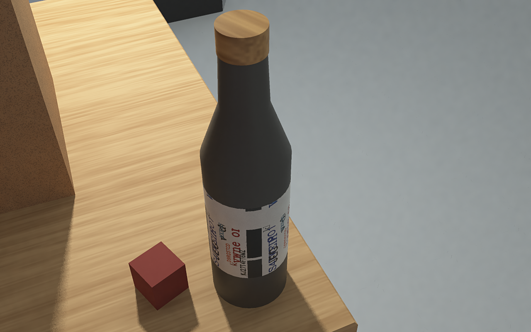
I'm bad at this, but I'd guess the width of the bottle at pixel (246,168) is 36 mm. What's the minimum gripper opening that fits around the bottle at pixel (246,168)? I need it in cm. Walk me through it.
Distance ≈ 36.6 cm
Edges: (200, 157), (291, 160)
Apparent size = sqrt((291 - 200)^2 + (160 - 157)^2) = 91 px
Focal length ≈ 580 px
Real size = distance * apparent size / focal length = 36.6 * 91 / 580 = 5.7 cm
